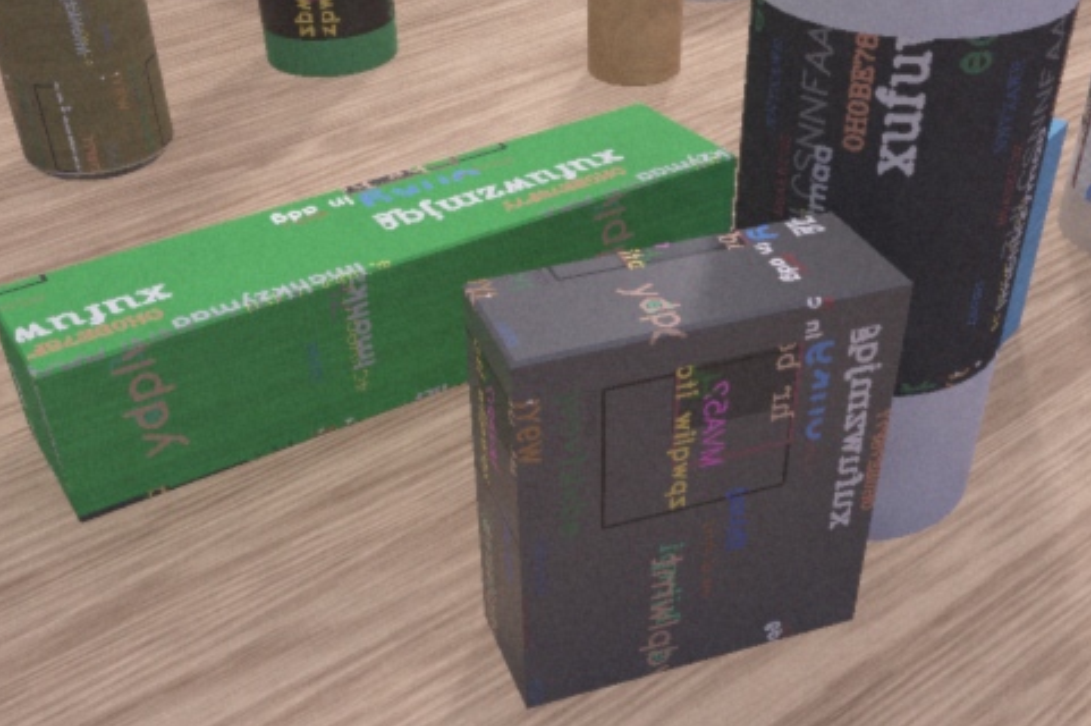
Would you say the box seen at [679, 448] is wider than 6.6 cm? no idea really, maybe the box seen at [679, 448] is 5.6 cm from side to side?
Yes.
